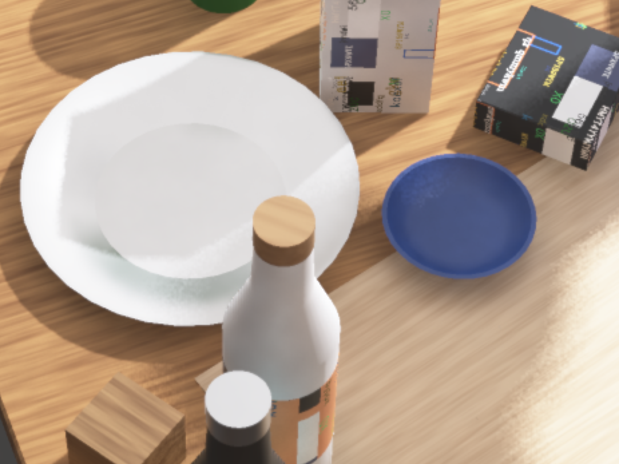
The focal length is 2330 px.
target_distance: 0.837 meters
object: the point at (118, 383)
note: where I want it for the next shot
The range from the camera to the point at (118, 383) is 1.276 meters.
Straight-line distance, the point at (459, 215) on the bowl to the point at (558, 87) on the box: 0.103 meters.
